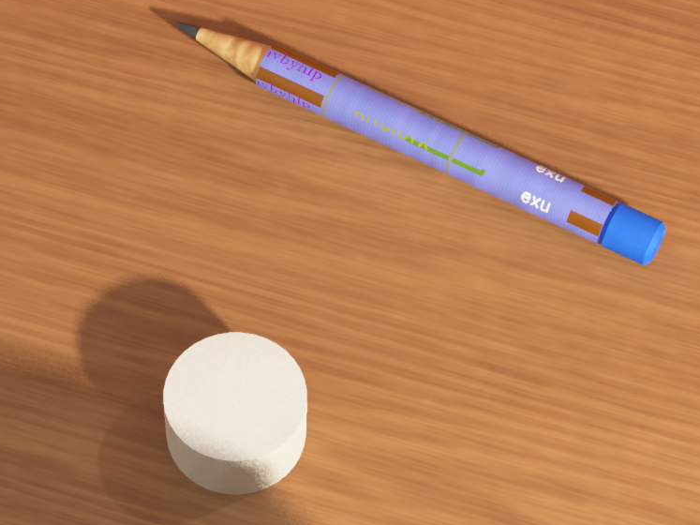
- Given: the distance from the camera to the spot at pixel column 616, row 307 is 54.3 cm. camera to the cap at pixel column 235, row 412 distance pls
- 50.8 cm
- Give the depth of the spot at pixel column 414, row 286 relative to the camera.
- 54.4 cm
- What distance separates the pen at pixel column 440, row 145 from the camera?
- 55.1 cm
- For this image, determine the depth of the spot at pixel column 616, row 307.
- 54.3 cm
